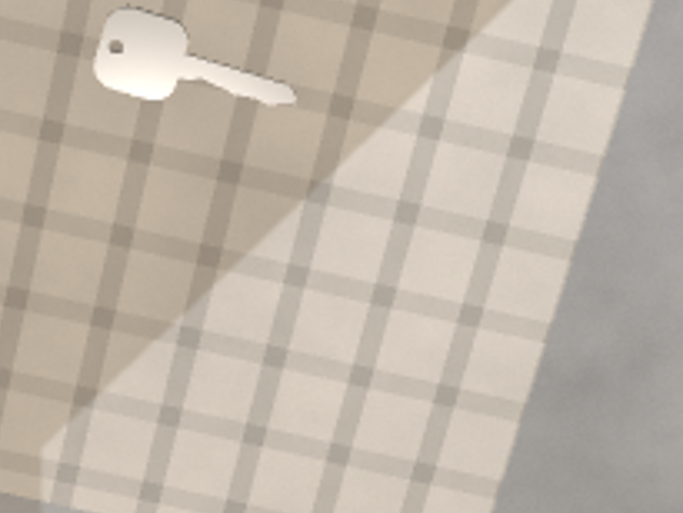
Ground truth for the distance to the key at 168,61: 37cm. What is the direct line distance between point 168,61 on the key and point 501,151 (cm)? 10cm
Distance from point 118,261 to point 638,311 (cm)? 15cm
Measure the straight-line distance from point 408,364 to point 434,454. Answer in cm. 3cm
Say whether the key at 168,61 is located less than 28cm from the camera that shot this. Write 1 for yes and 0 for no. 0
